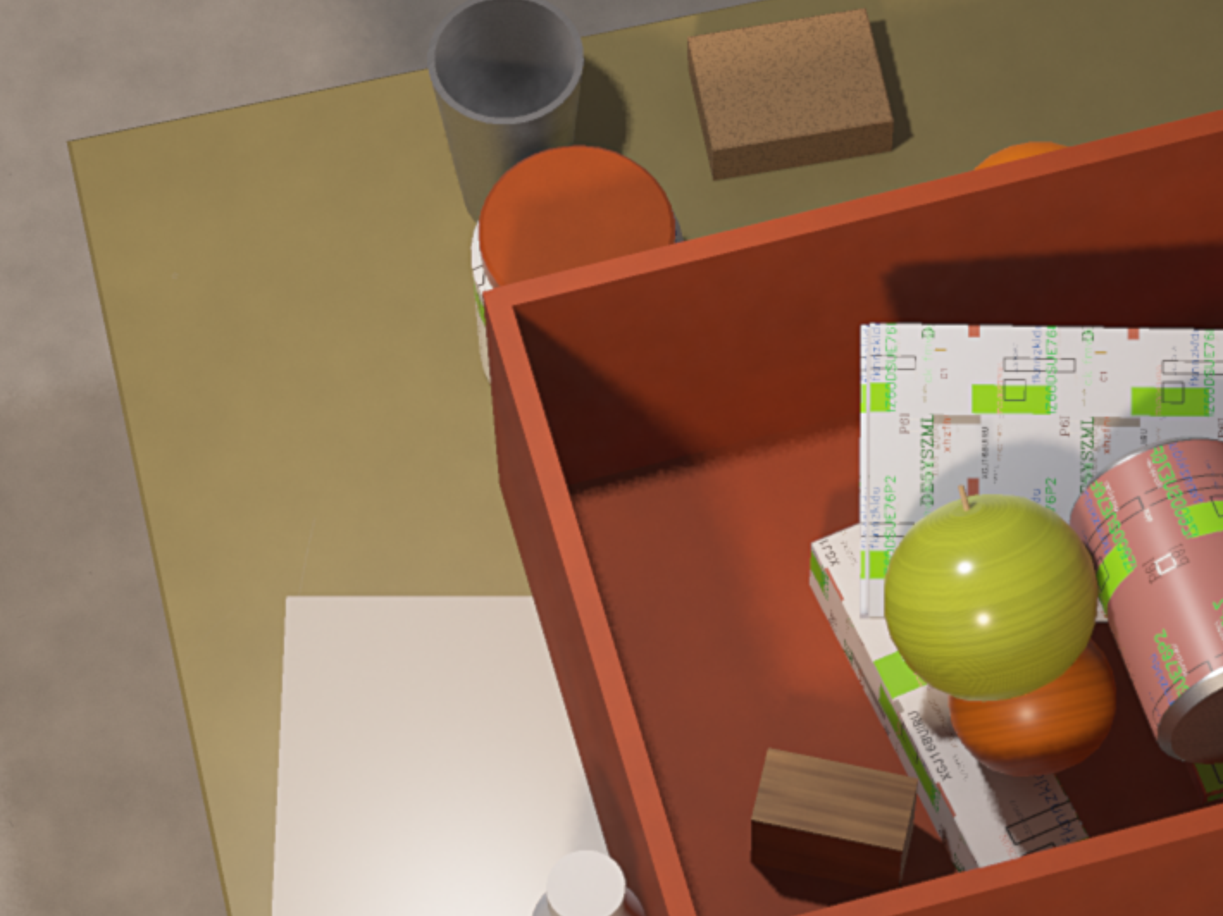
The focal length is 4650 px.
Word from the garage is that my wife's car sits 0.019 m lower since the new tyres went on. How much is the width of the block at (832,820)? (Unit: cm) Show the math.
Distance from the camera ≈ 188.1 cm
Edge pixels: (754, 804), (909, 836)
Size in the image = √((909 − 754)² + (836 − 804)²) = 158 px
Actual size = distance from the camera × size in the image ÷ focal length = 188.1 × 158 ÷ 4650 = 6.4 cm
